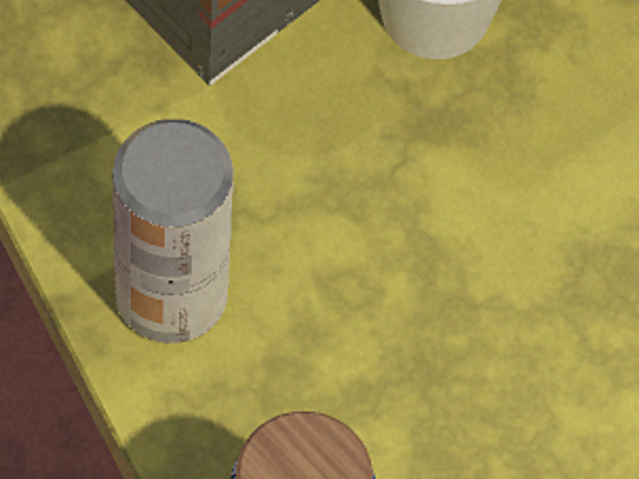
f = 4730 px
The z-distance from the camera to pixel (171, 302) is 2.2 metres.
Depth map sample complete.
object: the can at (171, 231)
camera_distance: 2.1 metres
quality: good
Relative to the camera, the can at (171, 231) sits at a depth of 2.1 metres.
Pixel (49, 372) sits 3 metres from the camera.
